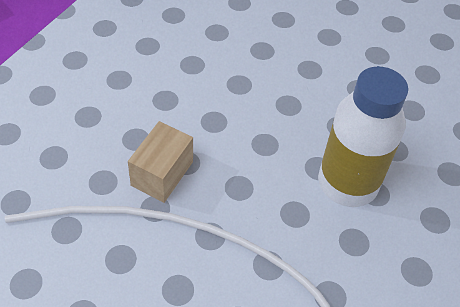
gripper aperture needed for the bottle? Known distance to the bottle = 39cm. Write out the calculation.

Depth ≈ 39.0 cm (given)
Edge pixels: (332, 125), (397, 147)
Span in pixels = √((397 - 332)² + (147 - 125)²) = 69 px
Focal length ≈ 650 px
Real span = depth × span in pixels / focal length = 39.0 × 69 / 650 = 4.1 cm
